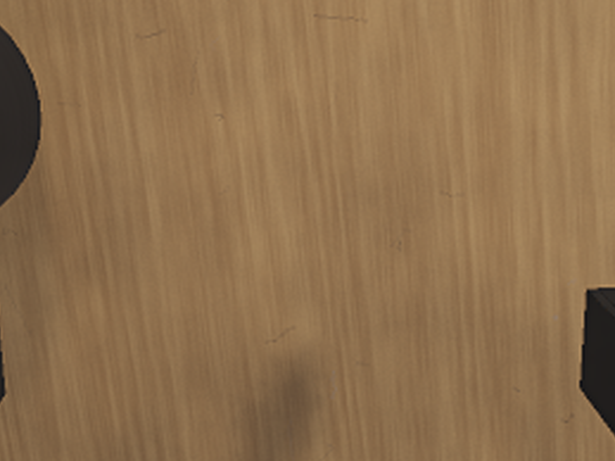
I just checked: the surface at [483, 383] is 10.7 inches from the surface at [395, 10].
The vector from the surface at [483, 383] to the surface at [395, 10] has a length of 10.7 inches.
